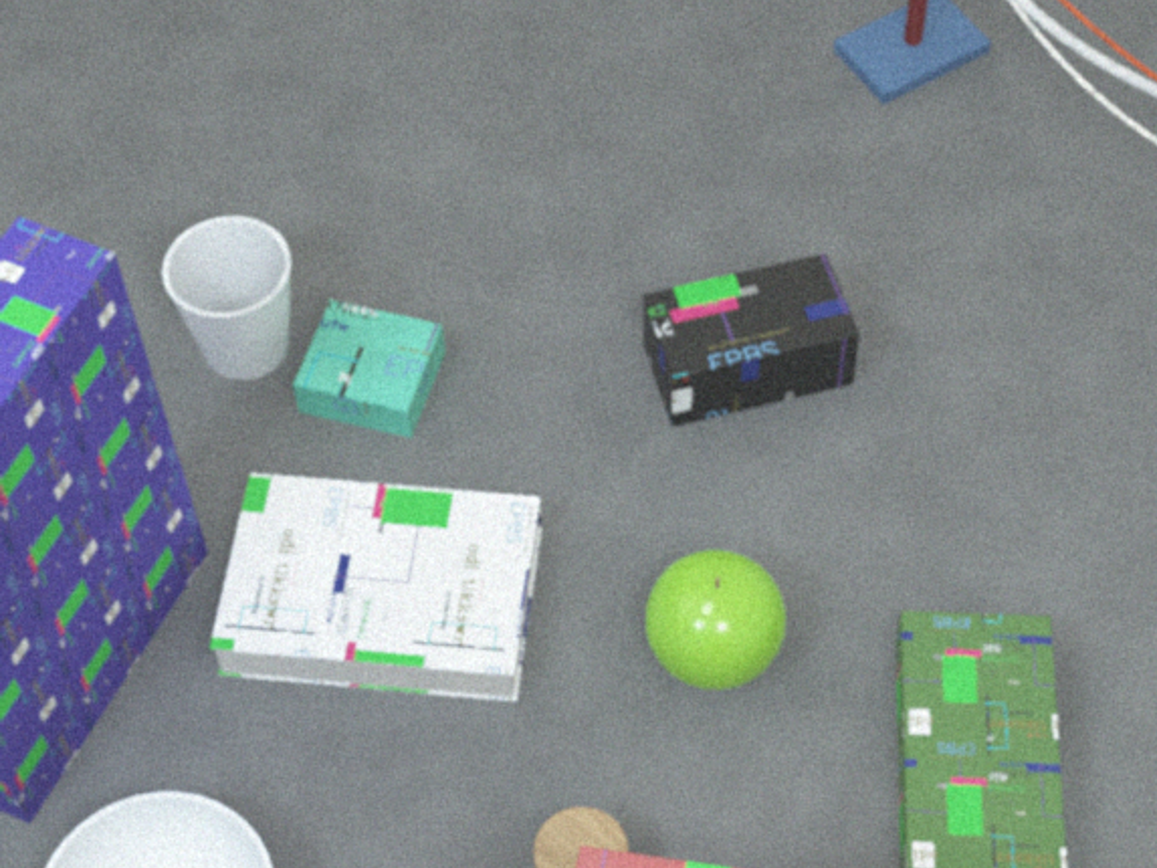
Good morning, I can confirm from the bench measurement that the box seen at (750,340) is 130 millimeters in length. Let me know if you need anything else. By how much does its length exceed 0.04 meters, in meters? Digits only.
0.09
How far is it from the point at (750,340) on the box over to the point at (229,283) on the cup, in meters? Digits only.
0.34
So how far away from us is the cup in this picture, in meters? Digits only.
1.47
